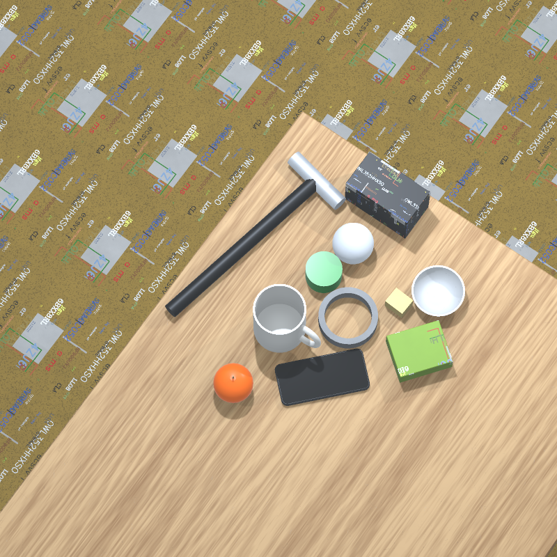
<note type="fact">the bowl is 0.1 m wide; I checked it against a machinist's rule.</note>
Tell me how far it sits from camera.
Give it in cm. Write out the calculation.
Physical size ≈ 10.0 cm (from the question)
Endpoints: (411, 290), (464, 290)
Size in pixels = 464 - 411 = 53 px
Focal length ≈ 3000 px
Distance from the camera = focal length * physical size / size in pixels = 3000 * 10.0 / 53 = 566.0 cm
